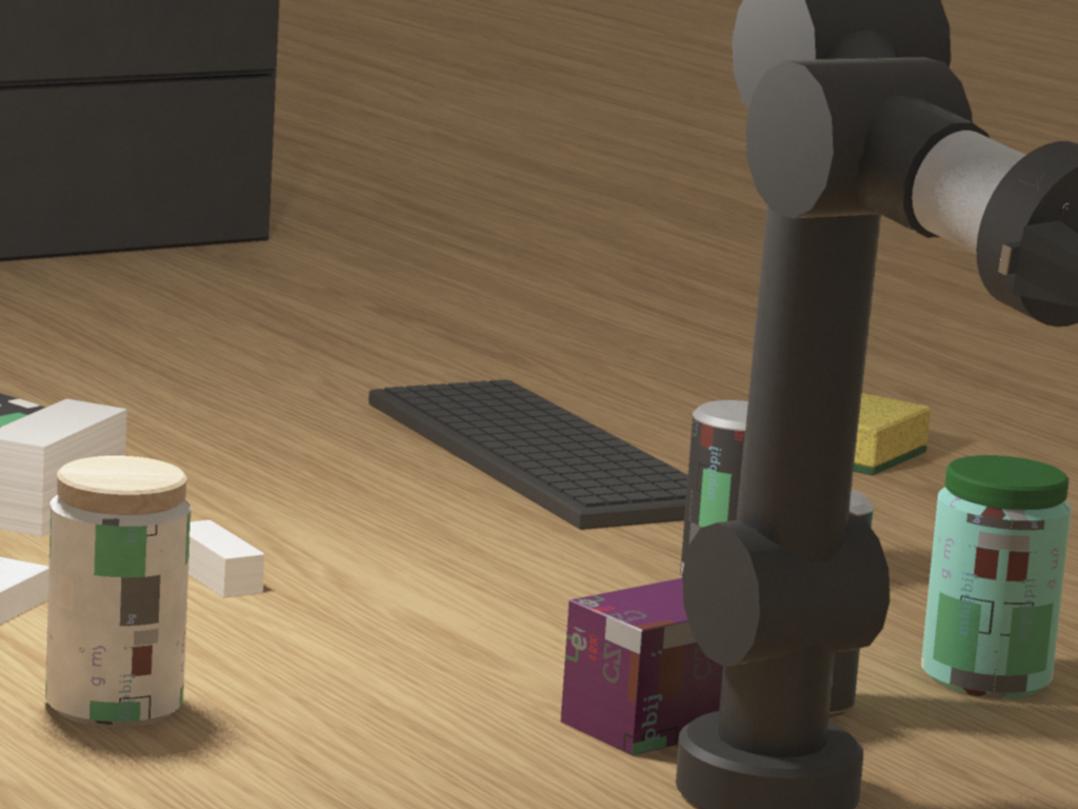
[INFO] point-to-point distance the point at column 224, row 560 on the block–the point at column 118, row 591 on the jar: 0.27 meters.
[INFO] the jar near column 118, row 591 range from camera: 1.9 meters.
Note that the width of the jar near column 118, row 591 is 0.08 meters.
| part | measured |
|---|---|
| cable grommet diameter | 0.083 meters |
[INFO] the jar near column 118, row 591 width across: 0.08 meters.
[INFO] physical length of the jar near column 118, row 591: 0.16 meters.
